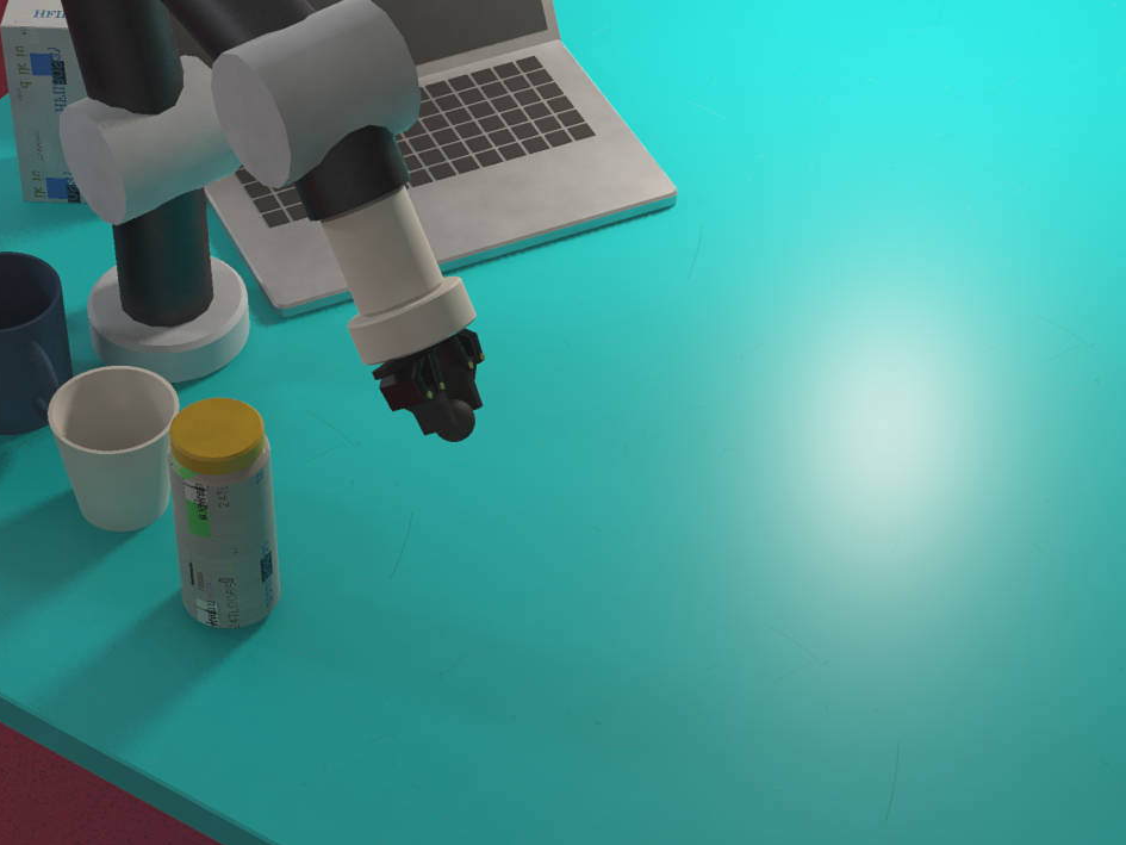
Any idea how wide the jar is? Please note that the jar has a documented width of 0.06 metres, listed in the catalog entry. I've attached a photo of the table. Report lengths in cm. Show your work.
True size = 6.0 cm (from the question)
Answer: 6.0 cm
